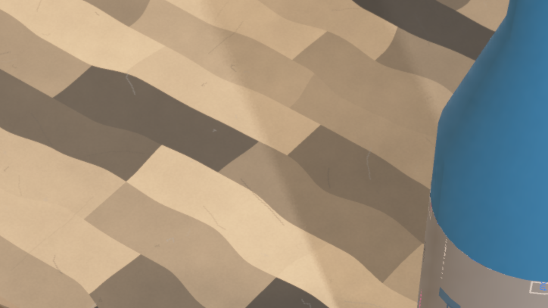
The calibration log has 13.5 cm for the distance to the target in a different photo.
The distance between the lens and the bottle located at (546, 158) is 45.6 cm.
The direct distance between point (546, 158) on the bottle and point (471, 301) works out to 5.7 cm.
